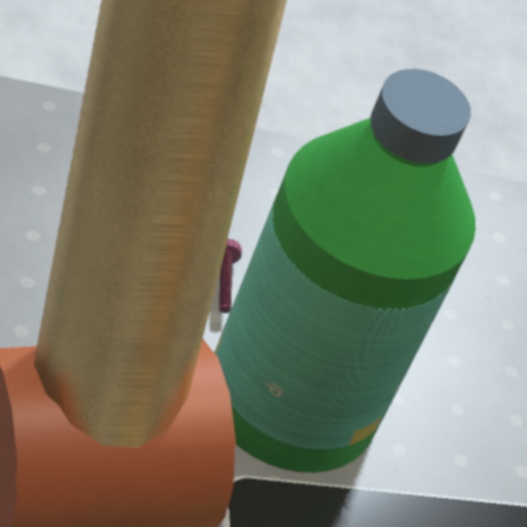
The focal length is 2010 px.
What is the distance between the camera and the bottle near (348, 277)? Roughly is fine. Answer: 0.66 metres.
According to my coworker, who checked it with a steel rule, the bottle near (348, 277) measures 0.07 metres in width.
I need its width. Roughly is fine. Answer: 0.07 metres.
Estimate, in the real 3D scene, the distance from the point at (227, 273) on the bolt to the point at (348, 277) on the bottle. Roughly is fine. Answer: 0.14 metres.
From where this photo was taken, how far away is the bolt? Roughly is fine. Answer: 0.82 metres.
